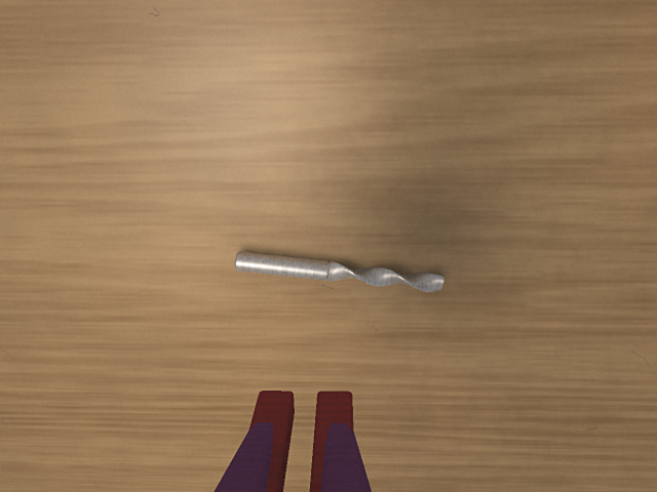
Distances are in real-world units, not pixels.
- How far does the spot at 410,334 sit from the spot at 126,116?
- 17.4cm.
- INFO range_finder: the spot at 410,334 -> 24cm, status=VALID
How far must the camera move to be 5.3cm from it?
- 18.7cm.
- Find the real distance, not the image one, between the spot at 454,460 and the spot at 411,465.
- 2.7cm.
